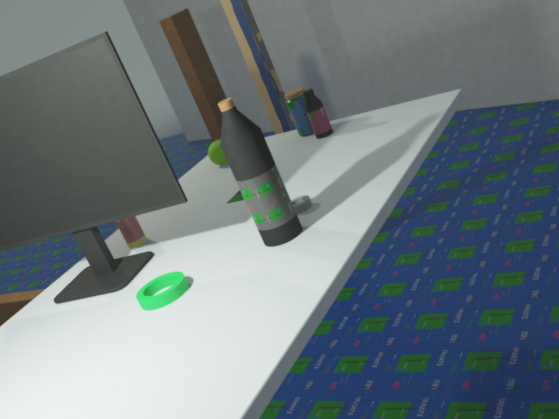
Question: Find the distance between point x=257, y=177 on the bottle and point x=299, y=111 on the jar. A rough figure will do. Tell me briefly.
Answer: 0.7 metres or so.

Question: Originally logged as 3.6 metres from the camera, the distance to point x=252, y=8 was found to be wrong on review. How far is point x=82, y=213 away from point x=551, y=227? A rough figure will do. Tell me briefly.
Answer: Somewhere around 2 metres.

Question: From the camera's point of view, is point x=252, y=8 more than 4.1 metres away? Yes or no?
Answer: yes

